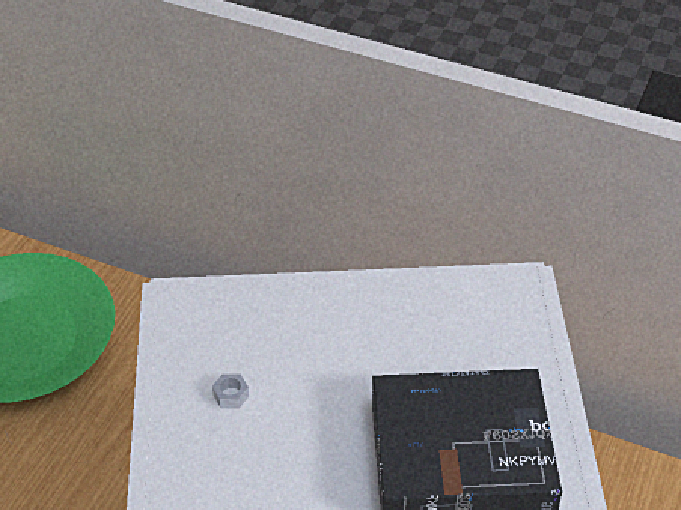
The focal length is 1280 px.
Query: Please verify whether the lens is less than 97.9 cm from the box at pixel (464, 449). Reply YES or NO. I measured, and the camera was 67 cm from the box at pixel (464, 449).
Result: YES
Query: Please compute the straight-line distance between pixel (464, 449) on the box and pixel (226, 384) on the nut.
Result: 14.5 cm
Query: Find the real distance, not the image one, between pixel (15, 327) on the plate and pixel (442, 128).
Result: 51.2 cm
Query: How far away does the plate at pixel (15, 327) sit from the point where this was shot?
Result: 133.6 cm
